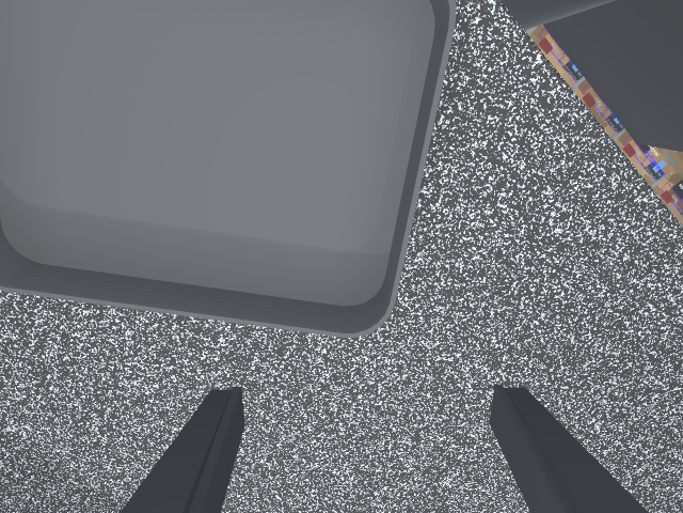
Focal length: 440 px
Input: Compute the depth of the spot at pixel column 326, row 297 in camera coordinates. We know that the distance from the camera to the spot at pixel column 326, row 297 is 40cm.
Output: 40cm
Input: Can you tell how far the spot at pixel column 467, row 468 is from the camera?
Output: 47.6cm
